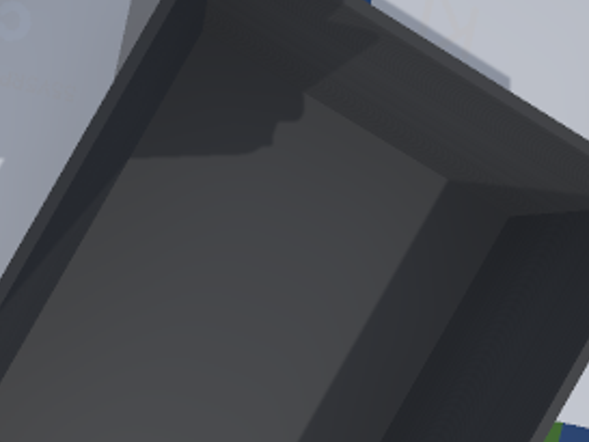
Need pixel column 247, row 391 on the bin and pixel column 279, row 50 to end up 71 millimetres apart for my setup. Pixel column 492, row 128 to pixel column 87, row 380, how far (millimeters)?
Estimated: 131 millimetres.

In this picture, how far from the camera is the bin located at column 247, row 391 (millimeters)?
Maybe 224 millimetres.

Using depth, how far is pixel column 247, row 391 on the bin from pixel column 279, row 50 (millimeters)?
Close to 99 millimetres.

